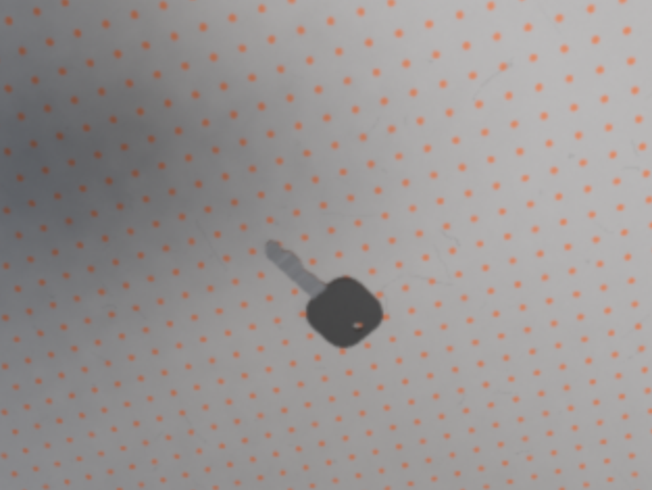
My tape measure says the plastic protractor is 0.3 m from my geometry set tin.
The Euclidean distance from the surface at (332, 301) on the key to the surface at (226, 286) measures 0.041 m.
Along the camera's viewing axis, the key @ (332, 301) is 0.276 m out.
